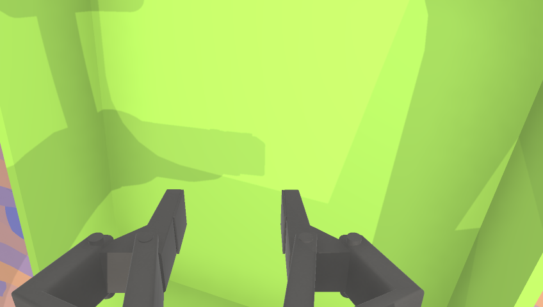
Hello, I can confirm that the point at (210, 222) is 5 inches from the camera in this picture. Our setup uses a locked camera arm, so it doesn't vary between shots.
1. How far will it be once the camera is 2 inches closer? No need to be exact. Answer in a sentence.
It works out to 3 inches.
